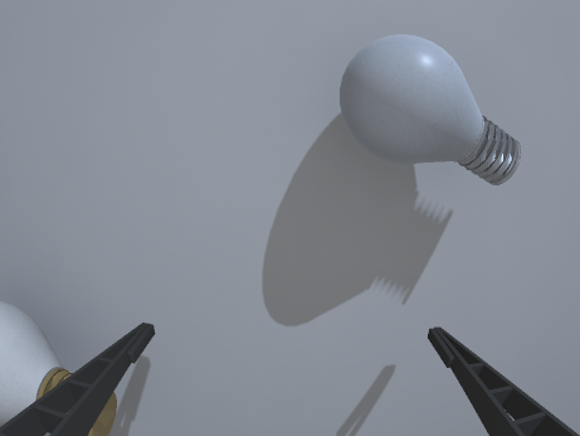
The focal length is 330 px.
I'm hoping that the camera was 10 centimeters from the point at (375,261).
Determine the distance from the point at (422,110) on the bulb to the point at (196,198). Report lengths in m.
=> 0.076
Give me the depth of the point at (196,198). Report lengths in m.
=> 0.11
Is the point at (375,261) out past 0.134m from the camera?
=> no
